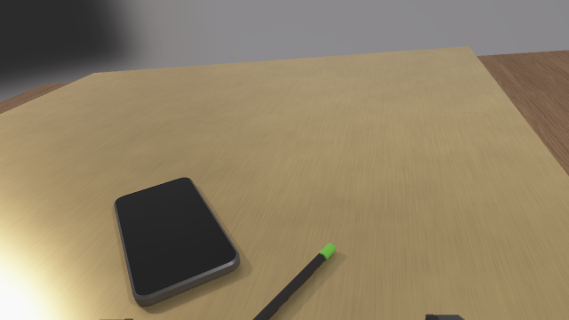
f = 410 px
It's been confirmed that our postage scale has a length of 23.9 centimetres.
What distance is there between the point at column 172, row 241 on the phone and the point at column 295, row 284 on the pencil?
I get 10.6 centimetres.
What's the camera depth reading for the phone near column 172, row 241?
The camera is 30.6 centimetres from the phone near column 172, row 241.
